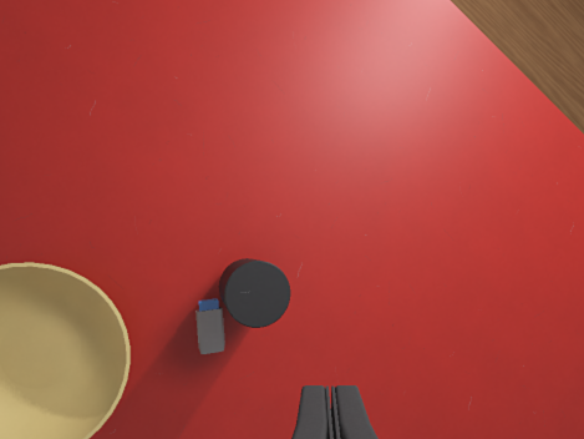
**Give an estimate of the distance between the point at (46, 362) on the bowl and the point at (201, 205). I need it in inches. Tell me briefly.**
Roughly 7.5 in.

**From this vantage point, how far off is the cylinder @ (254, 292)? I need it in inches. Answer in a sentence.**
I'd say 13.3 in.

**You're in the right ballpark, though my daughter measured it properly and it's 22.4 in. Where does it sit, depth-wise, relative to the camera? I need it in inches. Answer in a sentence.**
That's 22.4 in.

